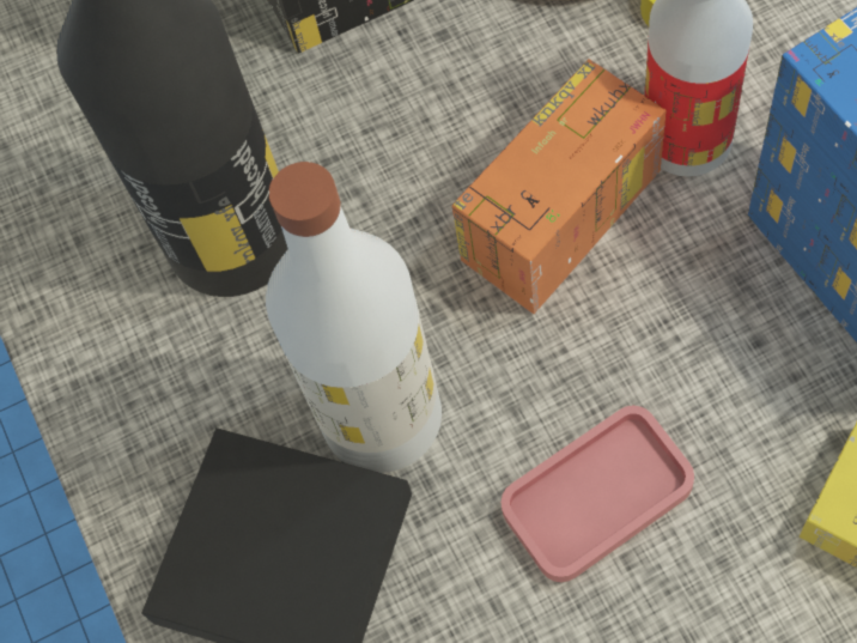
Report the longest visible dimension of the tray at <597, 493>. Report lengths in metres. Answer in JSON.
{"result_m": 0.111}

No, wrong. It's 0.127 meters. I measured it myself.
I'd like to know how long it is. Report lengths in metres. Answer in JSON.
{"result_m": 0.127}

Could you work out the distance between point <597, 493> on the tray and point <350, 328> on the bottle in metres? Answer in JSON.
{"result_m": 0.275}

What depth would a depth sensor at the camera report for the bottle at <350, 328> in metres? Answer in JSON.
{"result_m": 0.876}

